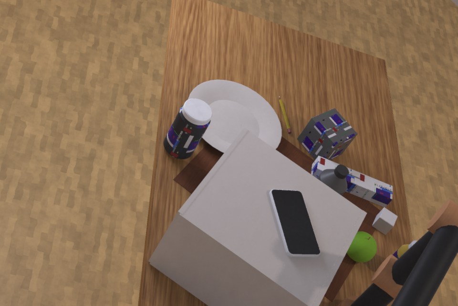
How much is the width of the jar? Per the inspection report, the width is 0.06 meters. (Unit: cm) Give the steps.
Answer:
Actual size = 6.0 cm (as stated)
There's nothing to calculate: the width is 6.0 cm.
